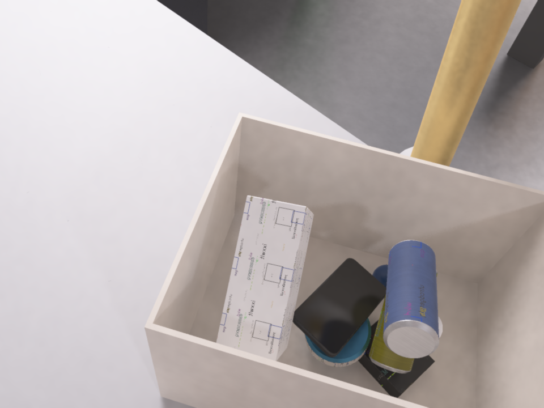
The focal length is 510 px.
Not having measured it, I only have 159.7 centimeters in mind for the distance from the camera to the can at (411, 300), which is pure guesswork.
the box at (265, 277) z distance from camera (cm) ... 53
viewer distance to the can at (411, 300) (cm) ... 51.5
